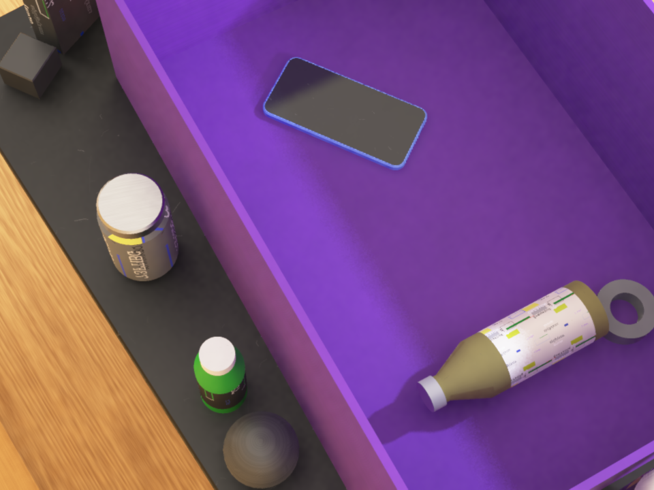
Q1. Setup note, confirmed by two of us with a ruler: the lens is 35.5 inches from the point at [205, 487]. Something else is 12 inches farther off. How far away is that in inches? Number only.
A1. 47.5

